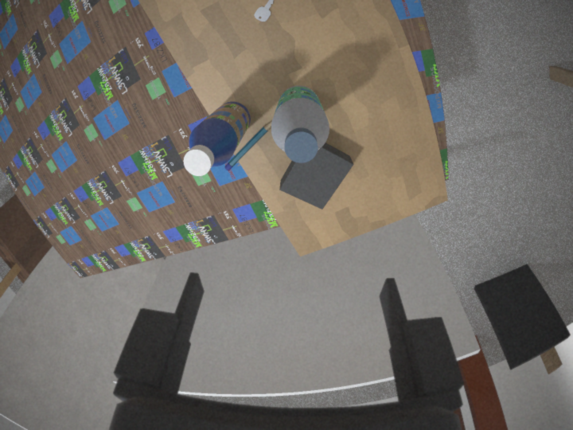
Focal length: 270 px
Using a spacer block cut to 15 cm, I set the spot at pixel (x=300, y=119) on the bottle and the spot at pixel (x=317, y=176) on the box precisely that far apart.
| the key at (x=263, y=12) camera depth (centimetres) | 25.8 |
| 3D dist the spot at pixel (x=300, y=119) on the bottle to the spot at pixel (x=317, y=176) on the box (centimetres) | 15 |
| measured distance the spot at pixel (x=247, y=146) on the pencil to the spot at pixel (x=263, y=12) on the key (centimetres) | 18.2 |
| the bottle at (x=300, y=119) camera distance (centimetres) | 21 |
